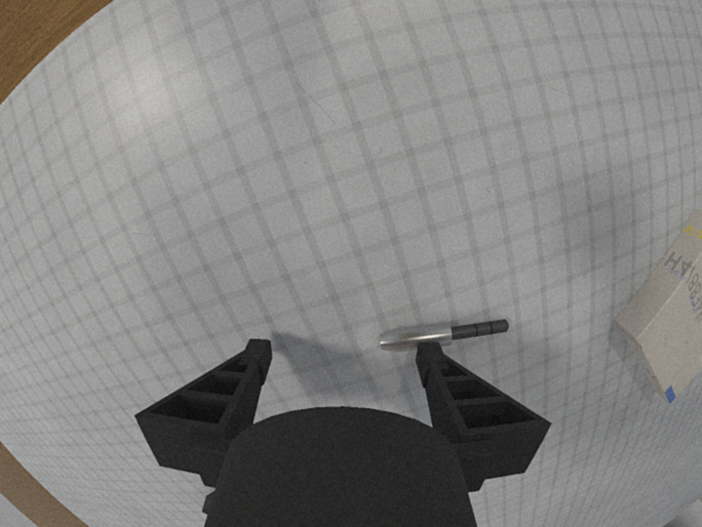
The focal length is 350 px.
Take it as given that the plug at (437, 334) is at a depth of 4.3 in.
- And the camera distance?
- 4.3 in
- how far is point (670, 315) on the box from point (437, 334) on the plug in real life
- Roughly 4.2 in
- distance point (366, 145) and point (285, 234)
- Roughly 1.4 in
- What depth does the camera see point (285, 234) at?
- Roughly 4.1 in
